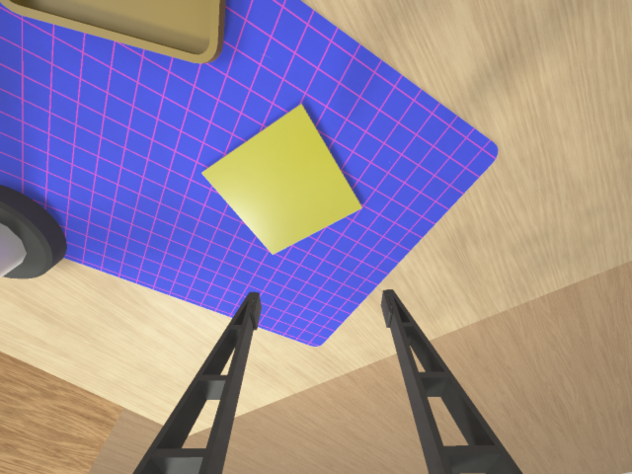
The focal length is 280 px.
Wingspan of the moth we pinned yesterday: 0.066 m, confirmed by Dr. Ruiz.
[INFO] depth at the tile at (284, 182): 0.219 m
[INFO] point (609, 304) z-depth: 1.441 m
